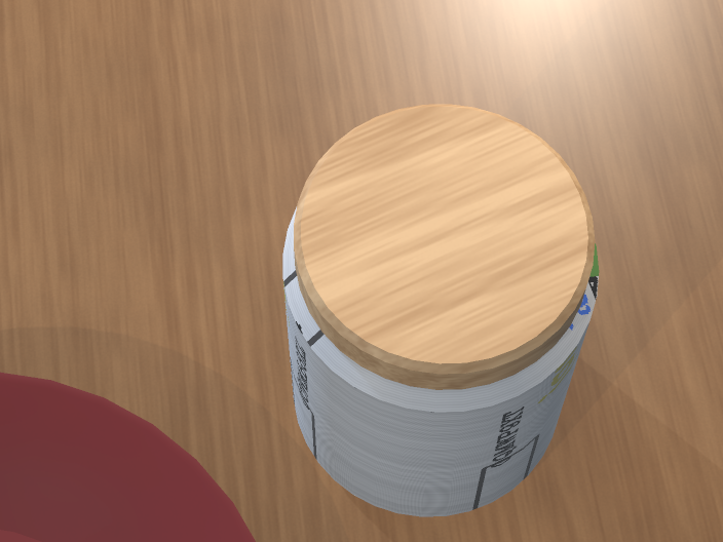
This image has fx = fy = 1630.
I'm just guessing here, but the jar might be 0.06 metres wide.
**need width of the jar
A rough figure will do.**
About 0.08 metres

